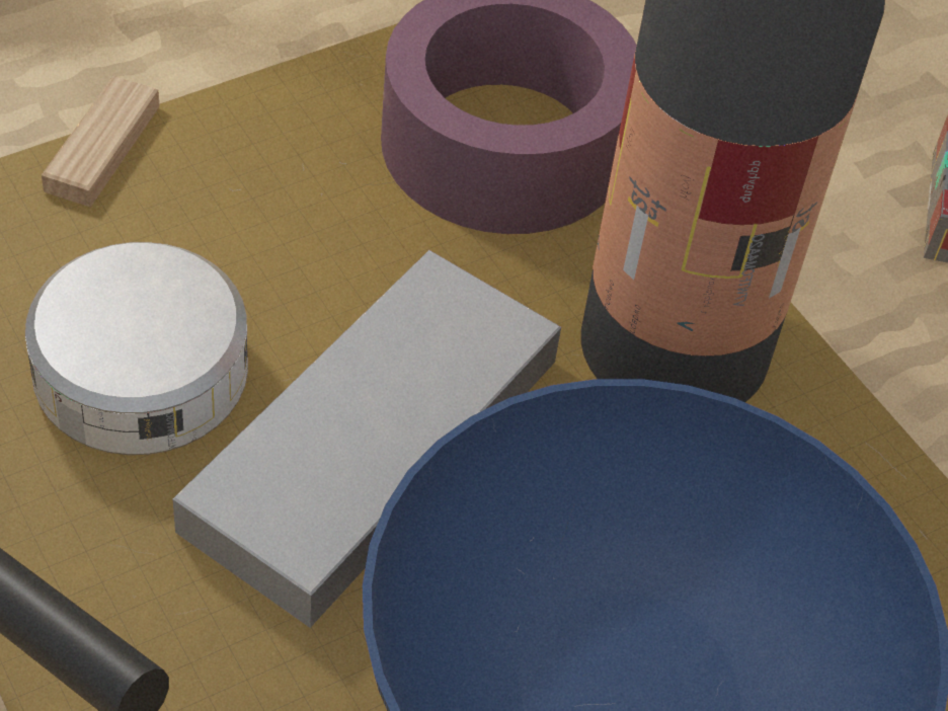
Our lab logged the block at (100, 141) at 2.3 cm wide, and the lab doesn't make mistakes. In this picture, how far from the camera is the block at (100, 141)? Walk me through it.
Actual size ≈ 2.3 cm (from the question)
Edges: (78, 125), (124, 156)
Size in the image = √((124 − 78)² + (156 − 125)²) = 55 px
Focal length ≈ 1860 px
Distance = focal length × actual size / size in the image = 1860 × 2.3 / 55 = 77.8 cm
